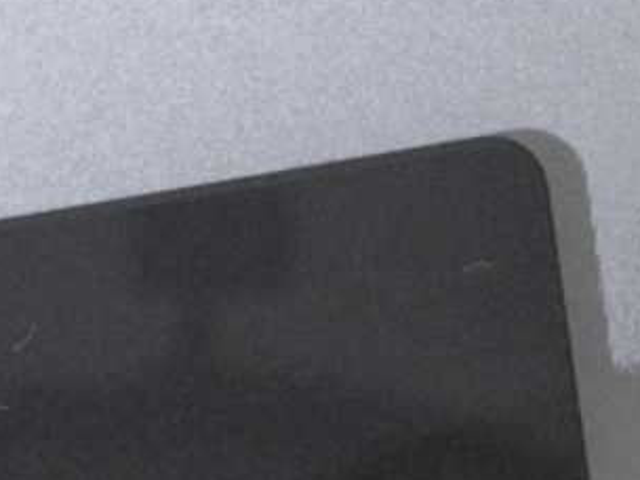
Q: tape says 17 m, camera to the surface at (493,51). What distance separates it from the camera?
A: Roughly 17.1 cm. The 17 m figure must have the wrong number or unit.
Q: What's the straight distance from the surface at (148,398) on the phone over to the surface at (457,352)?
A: 5.2 cm
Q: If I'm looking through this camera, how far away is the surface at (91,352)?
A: 15.5 cm
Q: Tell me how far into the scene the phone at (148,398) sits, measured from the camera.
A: 15.6 cm
